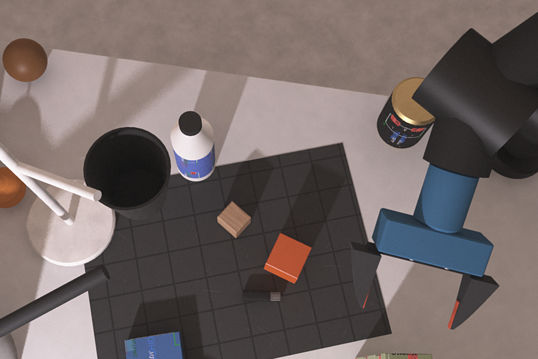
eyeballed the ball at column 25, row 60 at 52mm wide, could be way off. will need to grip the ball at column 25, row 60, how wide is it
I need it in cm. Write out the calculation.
Distance ~ 103.1 cm
Edges: (2, 60), (47, 60)
Size in the image = 47 - 2 = 45 px
Focal length ~ 680 px
Actual size = distance * size in the image / focal length = 103.1 * 45 / 680 = 6.8 cm
